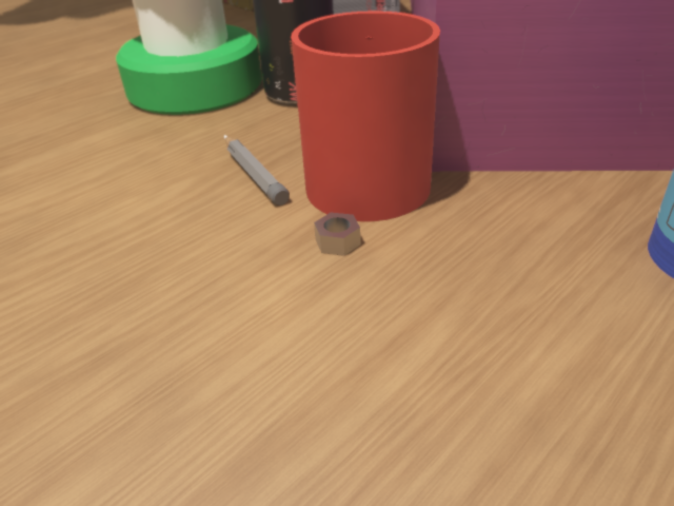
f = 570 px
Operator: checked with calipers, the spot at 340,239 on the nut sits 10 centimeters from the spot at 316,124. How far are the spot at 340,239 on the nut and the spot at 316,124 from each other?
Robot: The Euclidean distance from the spot at 340,239 on the nut to the spot at 316,124 measures 10 centimeters.
